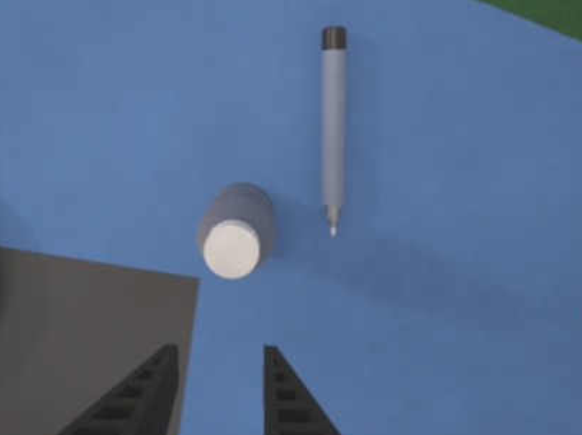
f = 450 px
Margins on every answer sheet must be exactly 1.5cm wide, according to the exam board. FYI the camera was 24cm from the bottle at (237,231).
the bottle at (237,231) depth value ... 24cm
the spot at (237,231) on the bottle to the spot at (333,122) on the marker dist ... 11.5cm
